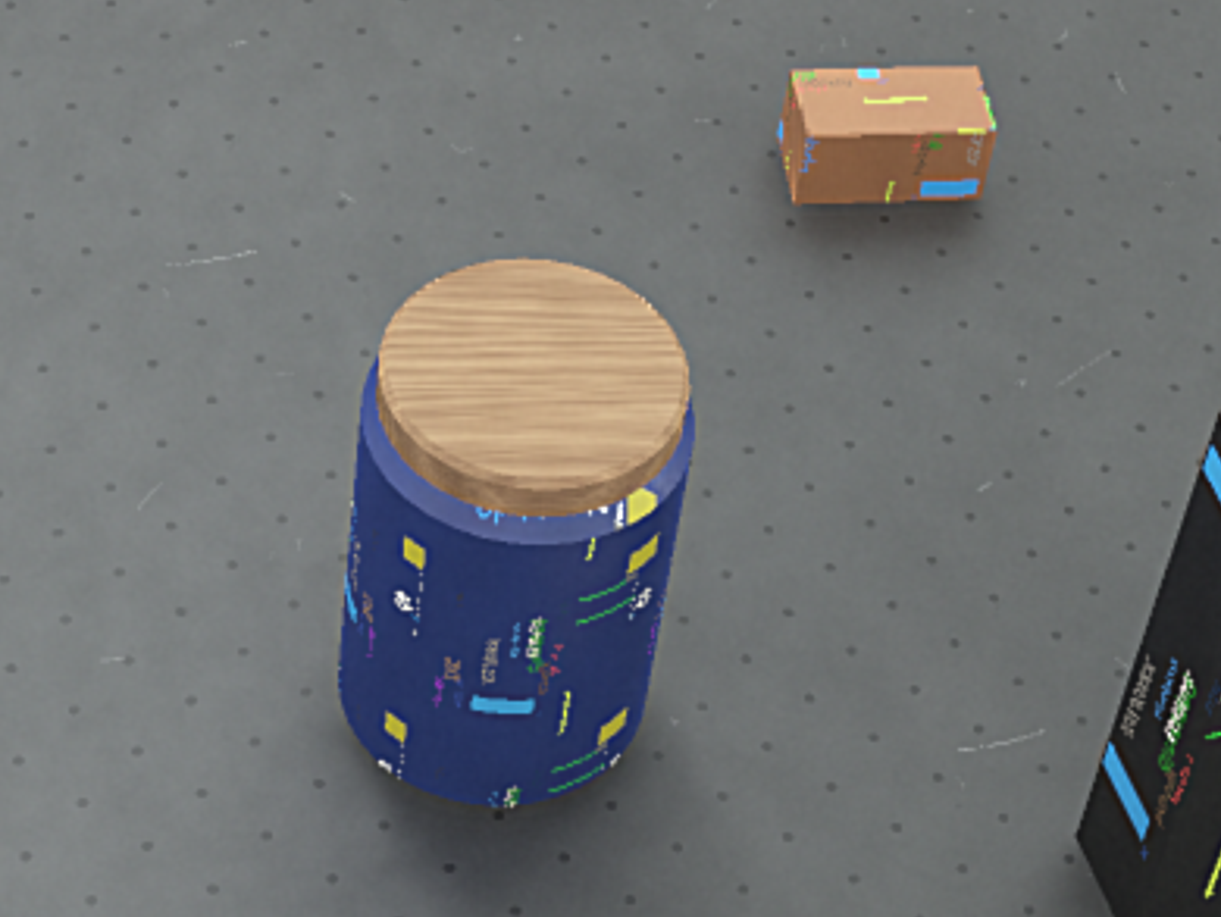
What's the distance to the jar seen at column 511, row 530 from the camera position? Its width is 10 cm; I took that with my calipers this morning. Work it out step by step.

True size = 10.0 cm (given)
Opposite edges: (351, 518), (672, 546)
Apparent size = sqrt((672 - 351)^2 + (546 - 518)^2) = 322 px
Focal length ≈ 3730 px
Depth = focal length * true size / apparent size = 3730 * 10.0 / 322 = 115.8 cm
